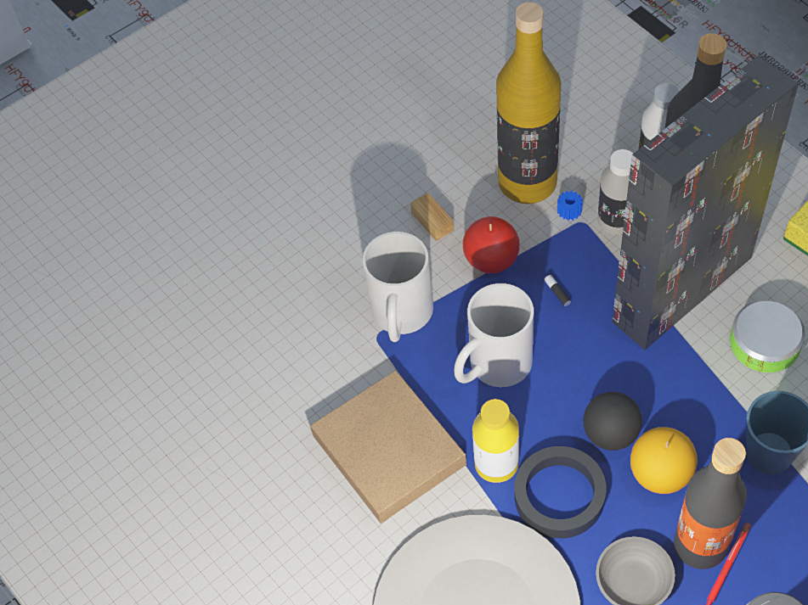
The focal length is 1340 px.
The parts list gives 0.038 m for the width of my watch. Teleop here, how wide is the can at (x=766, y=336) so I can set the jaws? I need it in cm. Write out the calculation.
Depth ≈ 157.2 cm
Edge pixels: (733, 324), (800, 348)
Size in the image = sqrt((800 - 733)^2 + (348 - 324)^2) = 71 px
True size = depth * size in the image / focal length = 157.2 * 71 / 1340 = 8.3 cm
